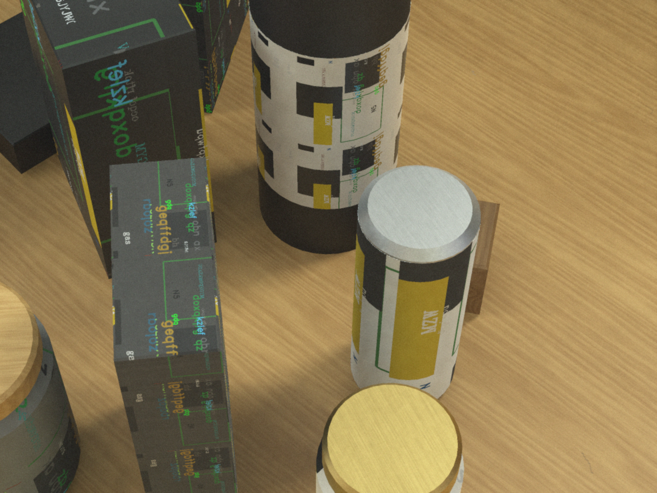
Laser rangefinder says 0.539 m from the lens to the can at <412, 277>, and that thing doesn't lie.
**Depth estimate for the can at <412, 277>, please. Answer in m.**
0.539

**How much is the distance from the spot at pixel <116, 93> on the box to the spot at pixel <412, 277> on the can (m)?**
0.16

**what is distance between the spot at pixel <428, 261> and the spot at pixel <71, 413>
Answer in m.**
0.19

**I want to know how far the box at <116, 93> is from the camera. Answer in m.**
0.577

